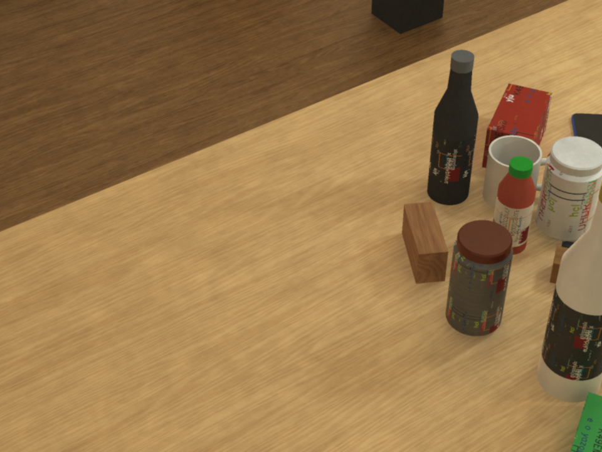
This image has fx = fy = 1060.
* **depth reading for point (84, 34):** 3129 millimeters.
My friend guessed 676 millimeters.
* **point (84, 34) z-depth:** 3129 millimeters.
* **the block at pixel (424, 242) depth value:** 1368 millimeters.
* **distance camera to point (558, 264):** 1363 millimeters.
